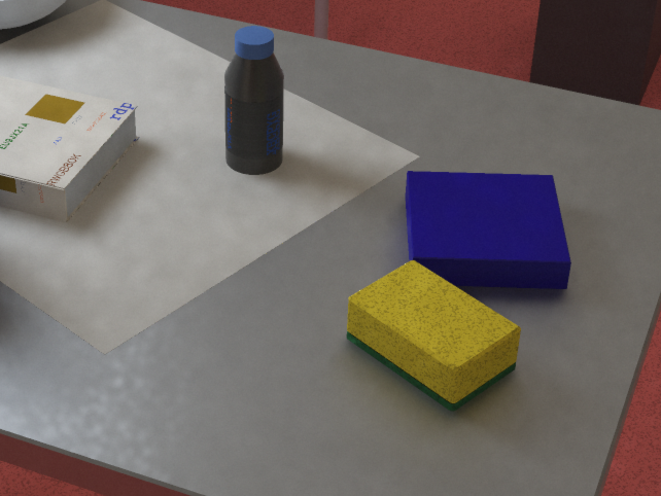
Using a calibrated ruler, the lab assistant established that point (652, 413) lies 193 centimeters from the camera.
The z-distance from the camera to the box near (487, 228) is 93 centimeters.
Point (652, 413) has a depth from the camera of 193 centimeters.
